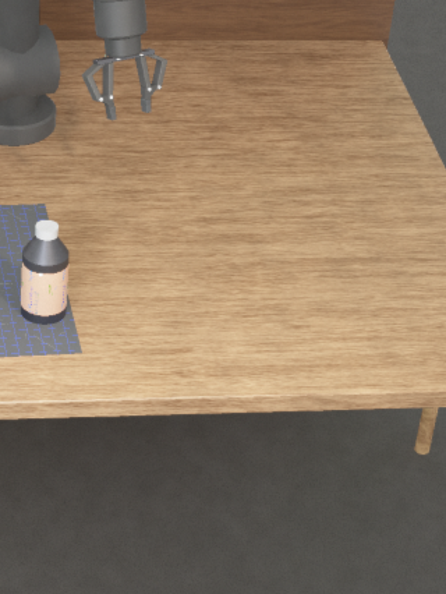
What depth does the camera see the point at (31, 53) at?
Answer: Approximately 286 cm.
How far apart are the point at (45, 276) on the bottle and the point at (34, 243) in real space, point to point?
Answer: Approximately 5 cm.
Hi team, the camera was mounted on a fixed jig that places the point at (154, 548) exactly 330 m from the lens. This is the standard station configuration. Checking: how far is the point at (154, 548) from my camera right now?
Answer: That 330 m doesn't fit this picture. I'd estimate 328 cm.
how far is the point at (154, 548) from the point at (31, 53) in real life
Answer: Approximately 93 cm.
